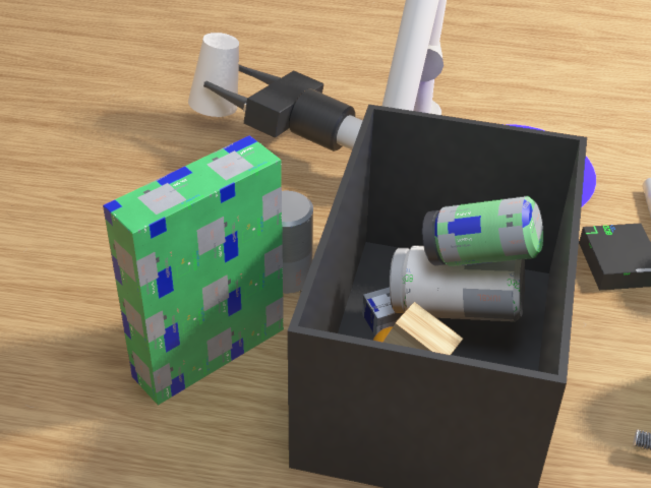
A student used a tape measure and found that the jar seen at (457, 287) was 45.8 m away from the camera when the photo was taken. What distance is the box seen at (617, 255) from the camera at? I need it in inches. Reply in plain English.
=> Maybe 52.4 inches.
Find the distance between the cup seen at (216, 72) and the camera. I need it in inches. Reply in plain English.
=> 58.2 inches or so.
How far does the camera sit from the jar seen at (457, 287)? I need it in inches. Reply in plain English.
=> That 45.8 m doesn't fit this picture. I'd estimate 45.8 inches.
